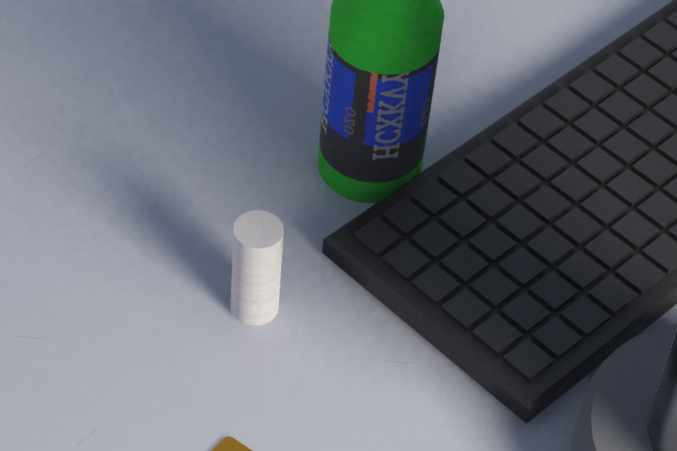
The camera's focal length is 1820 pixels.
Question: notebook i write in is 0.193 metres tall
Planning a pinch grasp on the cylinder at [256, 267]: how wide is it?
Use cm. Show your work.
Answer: Depth ~ 81.1 cm
Opposite edges: (231, 266), (280, 268)
Size in pixels = sqrt((280 - 231)**2 + (268 - 266)**2) = 49 px
Physical size = depth * size in pixels / focal length = 81.1 * 49 / 1820 = 2.2 cm
